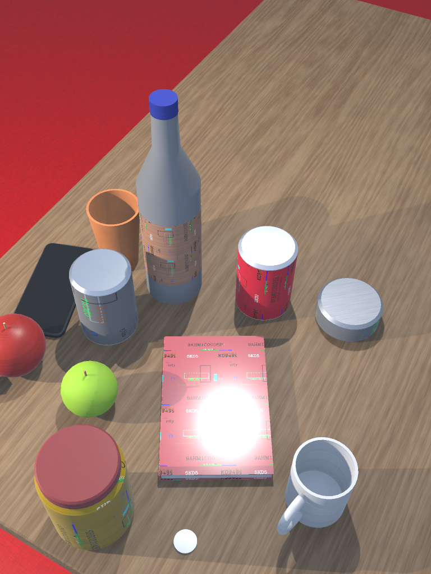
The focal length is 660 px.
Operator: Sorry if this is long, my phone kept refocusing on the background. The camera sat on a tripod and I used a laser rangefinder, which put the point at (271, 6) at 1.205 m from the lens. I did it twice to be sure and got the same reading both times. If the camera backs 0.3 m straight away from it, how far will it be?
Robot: Going by the figure you gave, it's 1.505 m.
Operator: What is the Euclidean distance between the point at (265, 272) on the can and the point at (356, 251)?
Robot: Straight line: 0.189 m.
